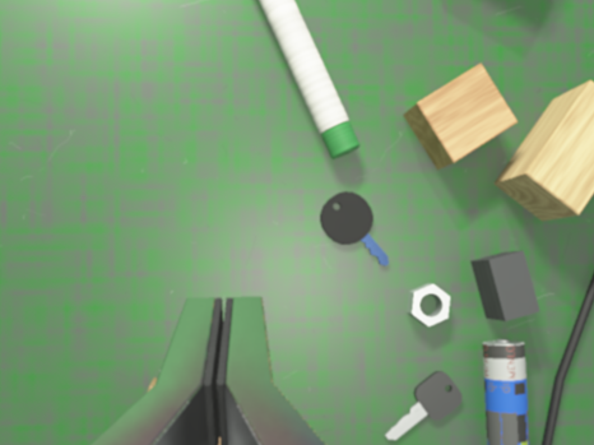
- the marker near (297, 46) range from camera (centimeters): 34
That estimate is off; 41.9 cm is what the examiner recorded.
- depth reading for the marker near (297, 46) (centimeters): 41.9
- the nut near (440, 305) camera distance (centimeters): 43
